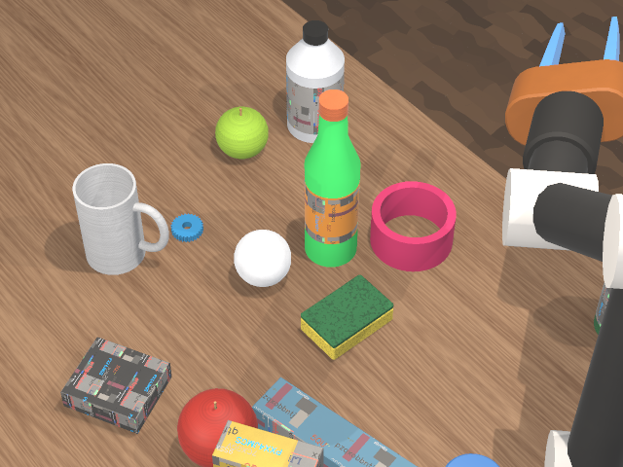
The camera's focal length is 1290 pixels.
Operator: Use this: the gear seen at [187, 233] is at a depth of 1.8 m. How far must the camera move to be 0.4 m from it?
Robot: That would be 1.4 m.
